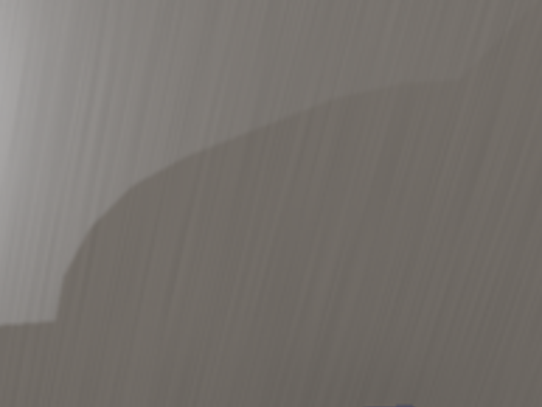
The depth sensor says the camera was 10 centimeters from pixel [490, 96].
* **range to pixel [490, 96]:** 10 centimeters.
